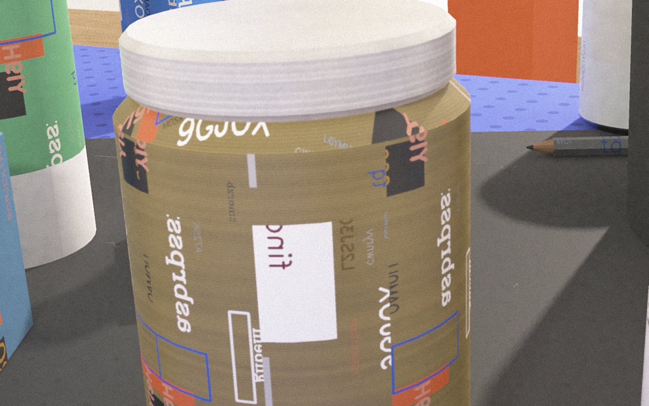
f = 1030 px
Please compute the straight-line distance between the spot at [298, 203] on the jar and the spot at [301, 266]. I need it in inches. Roughly 0.6 in.
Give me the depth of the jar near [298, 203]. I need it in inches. Looks like 8.4 in.
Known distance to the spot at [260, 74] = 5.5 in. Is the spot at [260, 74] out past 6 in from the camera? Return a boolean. false
